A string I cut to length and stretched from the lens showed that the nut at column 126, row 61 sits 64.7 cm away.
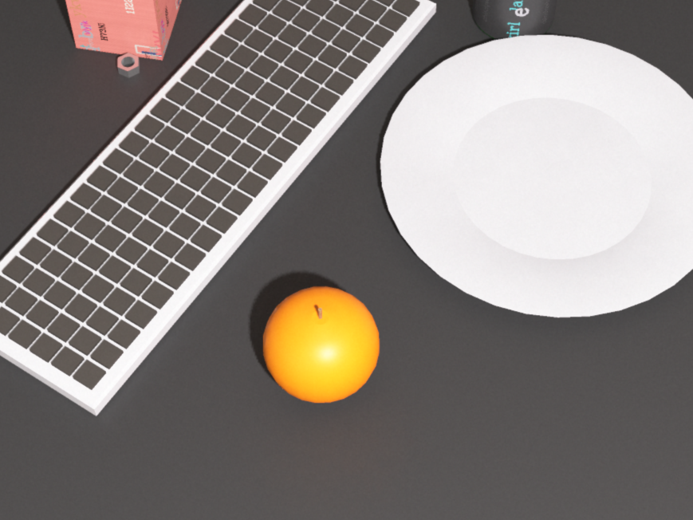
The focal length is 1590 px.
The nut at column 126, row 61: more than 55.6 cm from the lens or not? Yes.
